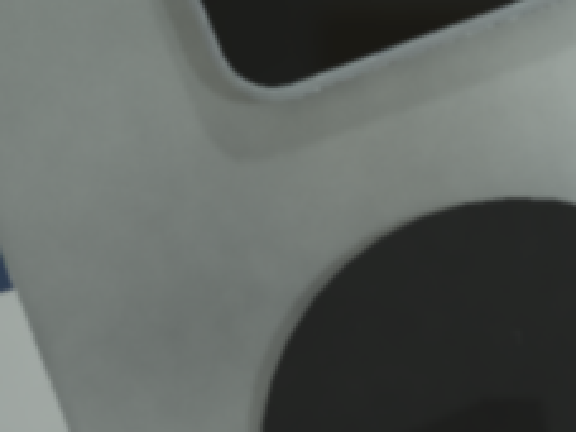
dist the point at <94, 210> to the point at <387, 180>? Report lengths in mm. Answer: Roughly 50 millimeters
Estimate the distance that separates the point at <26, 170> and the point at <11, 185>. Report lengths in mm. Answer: Roughly 4 millimeters
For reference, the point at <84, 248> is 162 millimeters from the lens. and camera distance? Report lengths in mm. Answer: 162 millimeters
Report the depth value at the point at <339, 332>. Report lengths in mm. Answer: Roughly 154 millimeters
